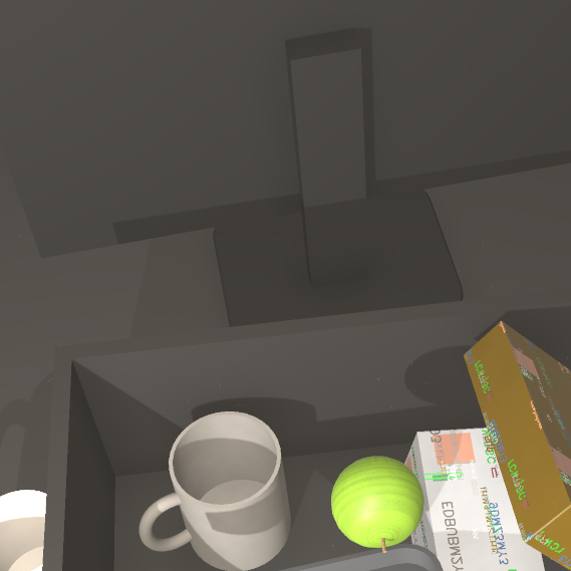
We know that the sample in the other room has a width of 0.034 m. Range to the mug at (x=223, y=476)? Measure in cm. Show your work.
Actual size ~ 9.5 cm
Edges: (169, 473), (288, 507)
Size in the image = sqrt((288 - 169)**2 + (507 - 473)**2) = 124 px
Focal length ~ 1160 px
Depth = focal length * actual size / size in the image = 1160 * 9.5 / 124 = 88.9 cm
